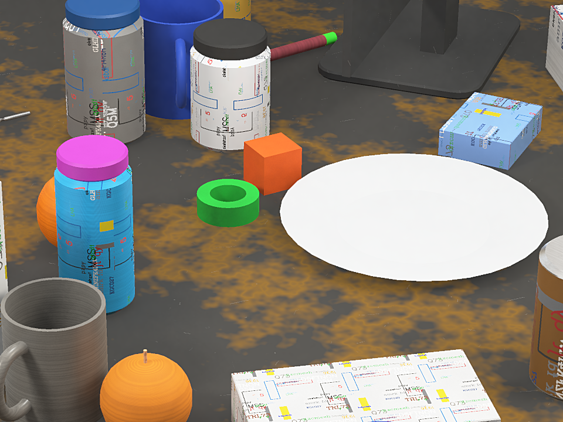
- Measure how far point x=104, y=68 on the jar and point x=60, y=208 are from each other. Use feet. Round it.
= 1
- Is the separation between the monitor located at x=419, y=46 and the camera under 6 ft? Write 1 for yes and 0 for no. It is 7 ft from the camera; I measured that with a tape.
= 0
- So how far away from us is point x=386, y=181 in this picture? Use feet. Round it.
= 6
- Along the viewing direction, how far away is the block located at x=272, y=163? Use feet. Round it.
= 6
